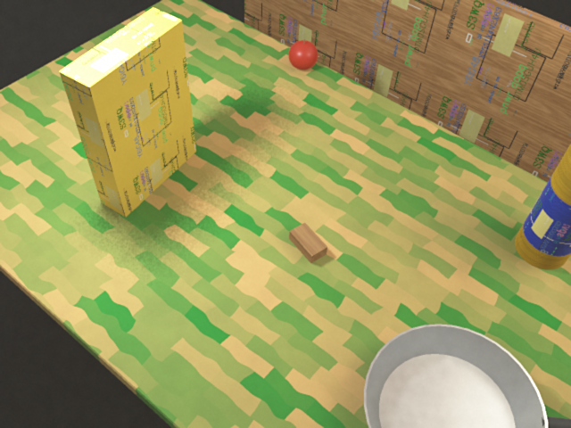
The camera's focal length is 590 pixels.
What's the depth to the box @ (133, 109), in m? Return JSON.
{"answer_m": 0.879}
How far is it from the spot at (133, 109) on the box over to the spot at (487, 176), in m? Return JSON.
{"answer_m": 0.646}
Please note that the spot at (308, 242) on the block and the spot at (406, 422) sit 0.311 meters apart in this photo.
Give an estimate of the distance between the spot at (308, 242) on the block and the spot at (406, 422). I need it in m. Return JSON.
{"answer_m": 0.311}
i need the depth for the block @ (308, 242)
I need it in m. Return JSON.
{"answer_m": 0.955}
